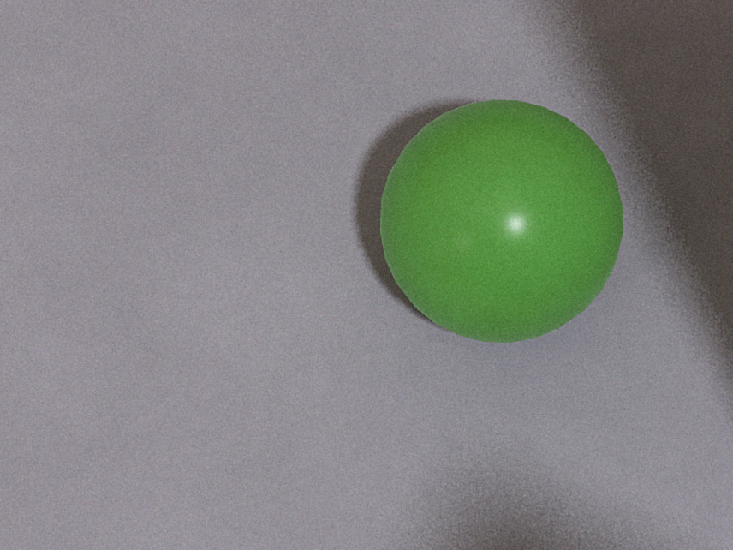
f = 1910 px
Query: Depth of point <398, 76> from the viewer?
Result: Roughly 346 millimeters.
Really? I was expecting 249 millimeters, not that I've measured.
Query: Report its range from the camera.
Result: Point <398, 76> sits about 346 millimeters away.
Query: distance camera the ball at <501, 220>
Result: The camera is 294 millimeters from the ball at <501, 220>.
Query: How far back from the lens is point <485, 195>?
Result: About 294 millimeters.
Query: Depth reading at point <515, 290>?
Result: Its depth is about 297 millimeters.
